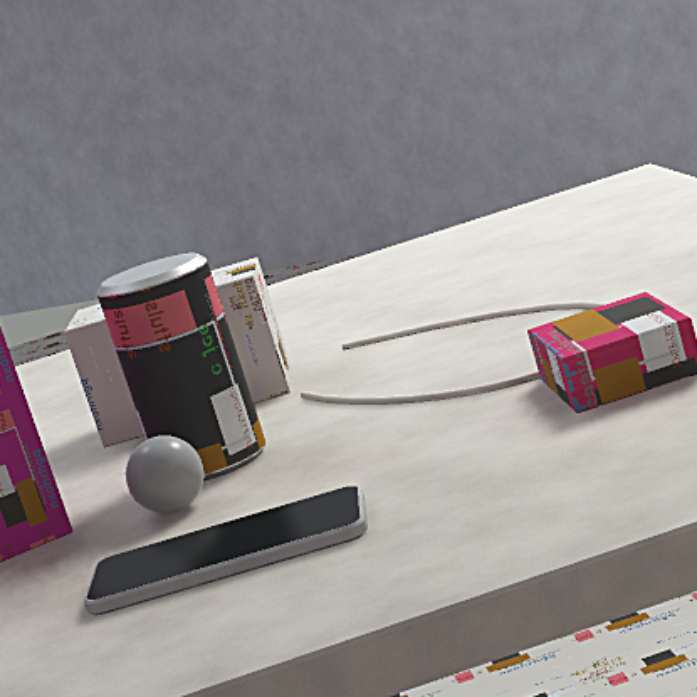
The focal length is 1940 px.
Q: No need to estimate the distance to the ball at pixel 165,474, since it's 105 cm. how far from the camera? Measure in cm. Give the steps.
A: Distance from the camera = 105.0 cm (your figure)
Answer: 105.0 cm
